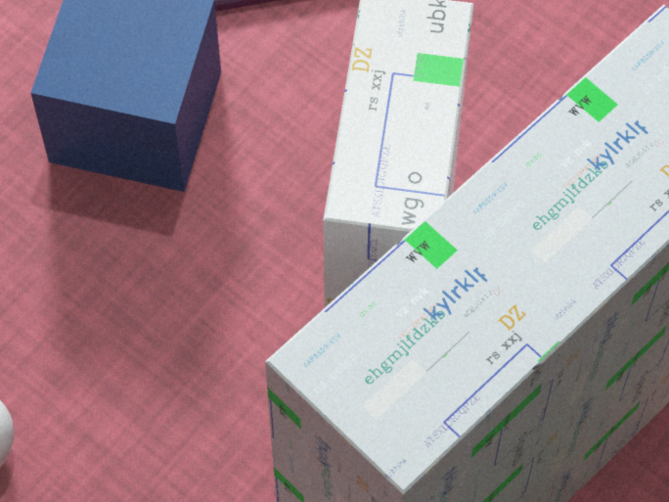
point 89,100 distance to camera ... 85.2 cm
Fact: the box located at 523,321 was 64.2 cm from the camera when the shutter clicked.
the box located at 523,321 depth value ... 64.2 cm
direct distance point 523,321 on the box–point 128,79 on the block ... 27.1 cm
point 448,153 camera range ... 71.4 cm
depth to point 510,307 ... 64.4 cm
